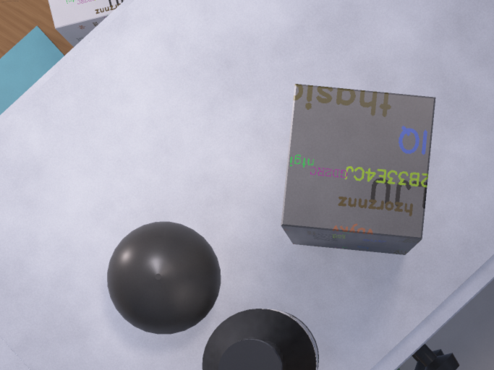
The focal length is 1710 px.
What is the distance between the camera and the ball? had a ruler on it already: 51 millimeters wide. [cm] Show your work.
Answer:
Real span = 5.1 cm (given)
Endpoints: (113, 303), (214, 252)
Span in pixels = √((214 - 113)² + (303 - 252)²) = 113 px
Depth = focal length · real span / span in pixels = 1710 · 5.1 / 113 = 77.2 cm
